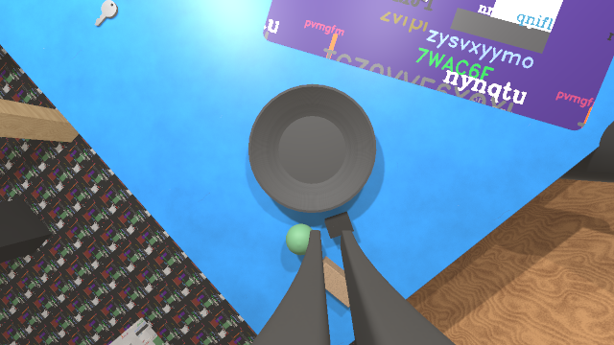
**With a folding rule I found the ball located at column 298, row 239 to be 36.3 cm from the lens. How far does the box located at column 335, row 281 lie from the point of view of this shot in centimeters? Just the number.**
38.2

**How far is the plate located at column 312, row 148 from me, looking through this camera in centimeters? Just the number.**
40

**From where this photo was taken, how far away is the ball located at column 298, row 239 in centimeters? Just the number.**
36.3

